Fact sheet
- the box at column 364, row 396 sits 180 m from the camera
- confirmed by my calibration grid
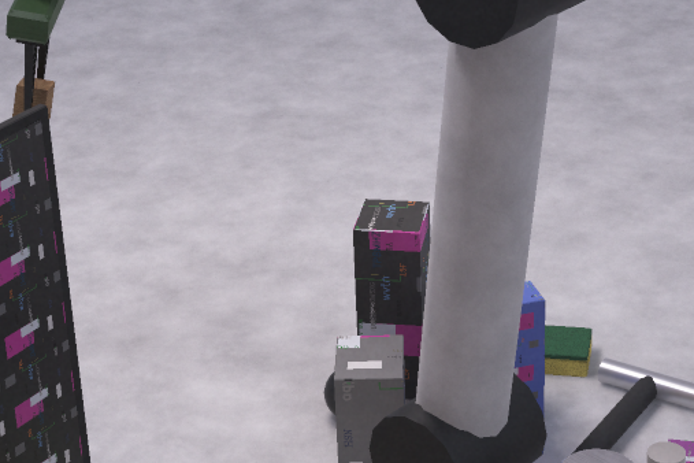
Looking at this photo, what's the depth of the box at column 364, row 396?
About 178 cm, going by the photo. Is 180 m a typo?
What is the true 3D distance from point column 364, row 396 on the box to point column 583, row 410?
About 27 cm.
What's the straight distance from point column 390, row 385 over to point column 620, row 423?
Around 25 cm, point to point.
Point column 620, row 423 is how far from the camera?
The depth is 185 cm.
